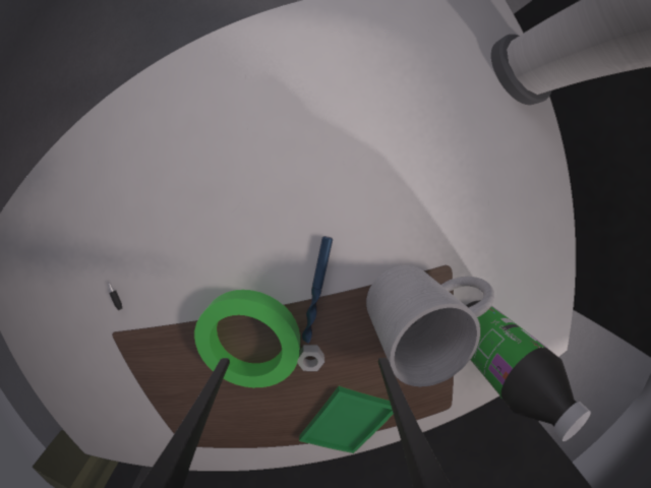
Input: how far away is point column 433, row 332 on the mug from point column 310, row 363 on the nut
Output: Approx. 134 millimeters
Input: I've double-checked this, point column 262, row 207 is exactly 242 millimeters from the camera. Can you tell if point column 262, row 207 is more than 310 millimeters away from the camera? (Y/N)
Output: N
